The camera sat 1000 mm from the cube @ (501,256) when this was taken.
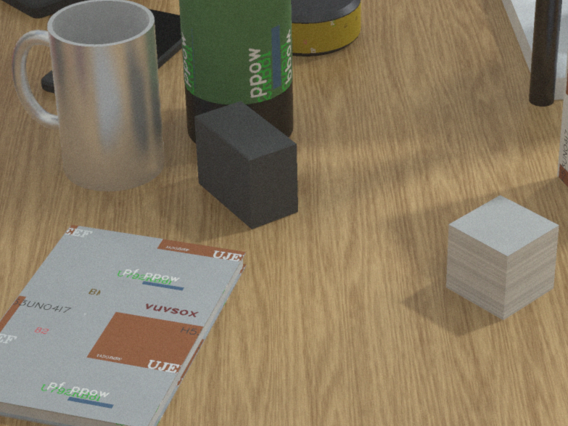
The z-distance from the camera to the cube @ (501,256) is 1000 mm.
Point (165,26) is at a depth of 1363 mm.
